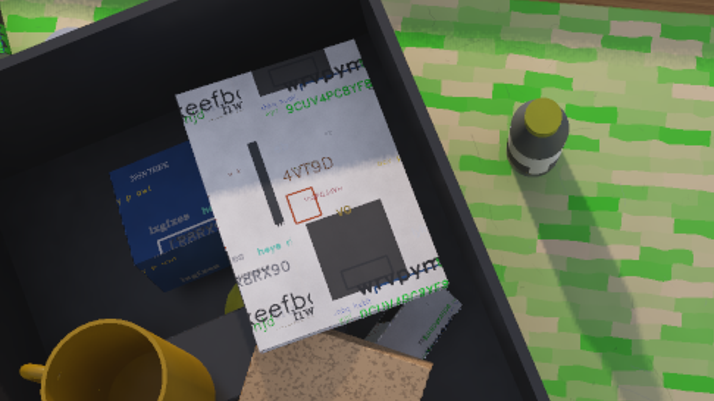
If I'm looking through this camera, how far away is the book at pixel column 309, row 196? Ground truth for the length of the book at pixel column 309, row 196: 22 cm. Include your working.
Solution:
Actual size: about 22.0 cm, as given
Edges: (270, 66), (354, 318)
Size in pixels = sqrt((354 - 270)^2 + (318 - 66)^2) = 266 px
Focal length: about 1030 px
Distance from the camera = focal length * actual size / size in pixels = 1030 * 22.0 / 266 = 85.2 cm
